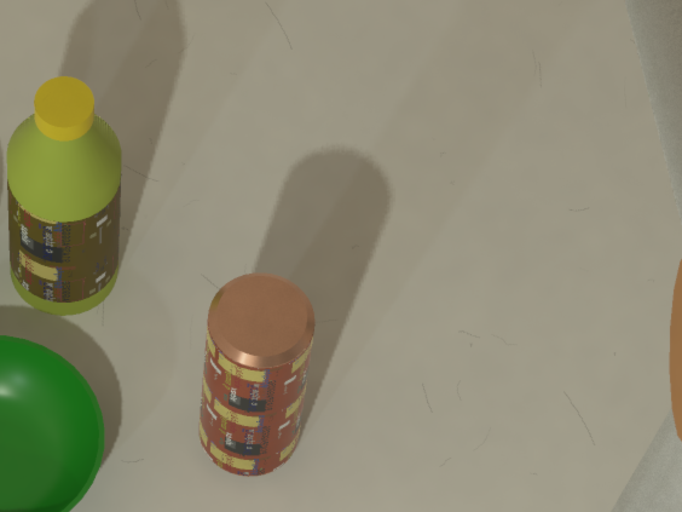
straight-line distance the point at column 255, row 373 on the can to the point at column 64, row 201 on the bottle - 13.6 centimetres
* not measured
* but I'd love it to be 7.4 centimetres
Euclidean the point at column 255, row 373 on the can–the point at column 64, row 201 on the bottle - 13.6 centimetres
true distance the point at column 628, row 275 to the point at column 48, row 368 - 32.5 centimetres
